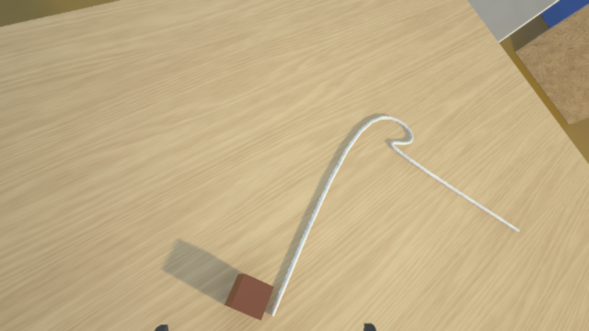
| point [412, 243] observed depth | 30.2 cm |
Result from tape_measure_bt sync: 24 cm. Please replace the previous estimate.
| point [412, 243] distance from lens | 24 cm |
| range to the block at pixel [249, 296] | 17 cm |
